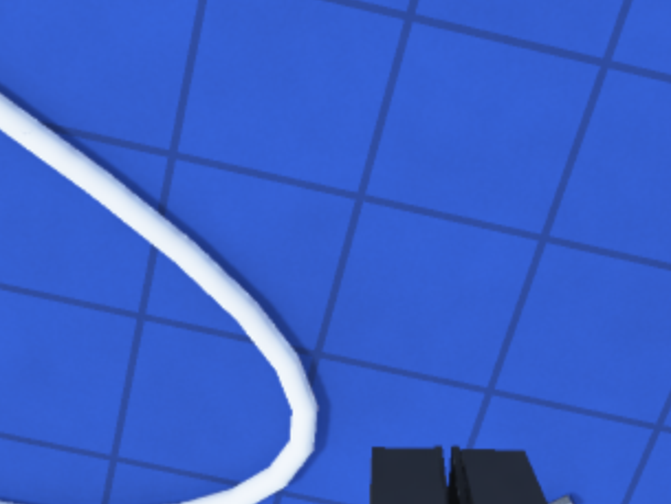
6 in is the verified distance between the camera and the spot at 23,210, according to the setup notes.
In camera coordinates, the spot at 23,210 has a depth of 6 in.
